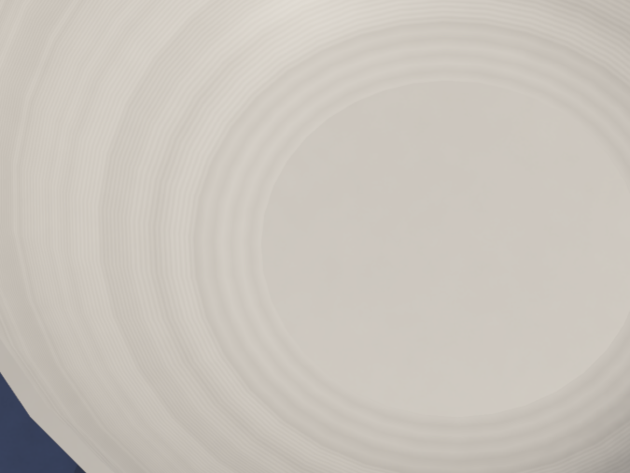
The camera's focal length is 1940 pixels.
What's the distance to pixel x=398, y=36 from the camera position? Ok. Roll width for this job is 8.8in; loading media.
16.1in.
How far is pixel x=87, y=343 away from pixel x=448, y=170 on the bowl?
3.4in.
